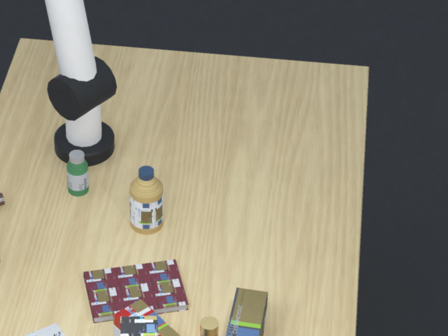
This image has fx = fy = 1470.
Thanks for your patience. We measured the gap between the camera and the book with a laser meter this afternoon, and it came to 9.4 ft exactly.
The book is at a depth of 9.4 ft.
